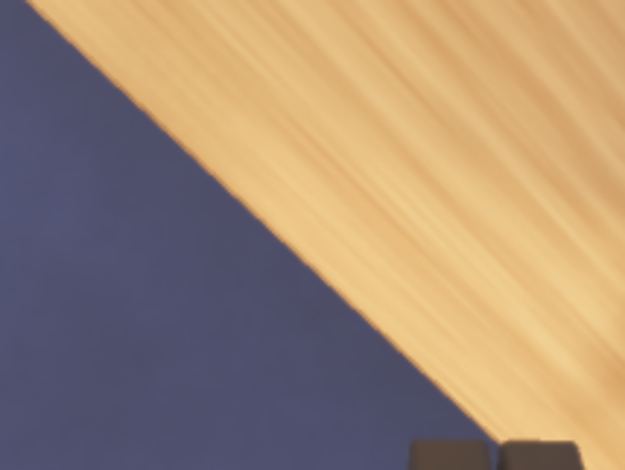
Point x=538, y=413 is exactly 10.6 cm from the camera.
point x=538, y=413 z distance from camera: 10.6 cm
